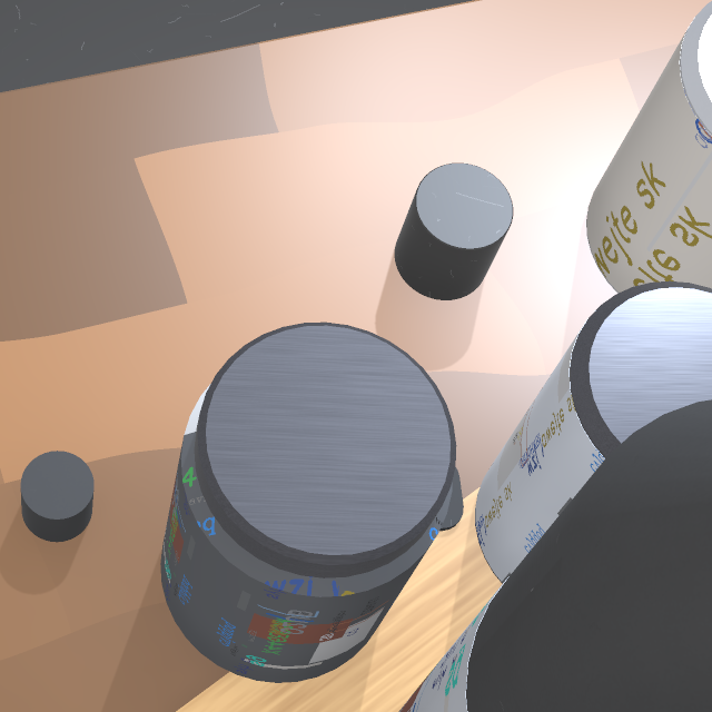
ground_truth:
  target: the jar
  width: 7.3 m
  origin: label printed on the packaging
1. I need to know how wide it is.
Roughly 7.3 cm. The 7.3 m figure must have the wrong number or unit.
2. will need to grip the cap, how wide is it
Close to 2.2 cm.
